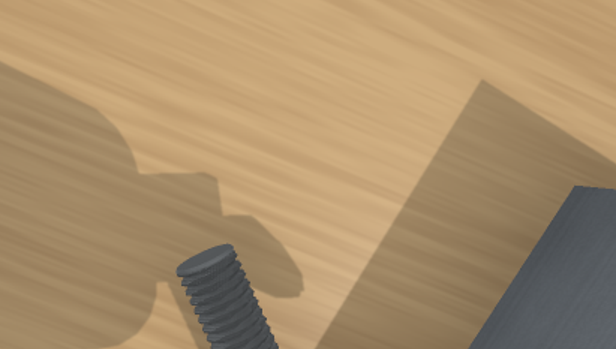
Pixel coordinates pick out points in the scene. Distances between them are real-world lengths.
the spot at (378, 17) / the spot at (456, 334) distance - 0.091 metres
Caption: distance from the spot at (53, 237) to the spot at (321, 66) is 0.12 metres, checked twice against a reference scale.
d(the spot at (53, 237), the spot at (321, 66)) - 0.12 metres
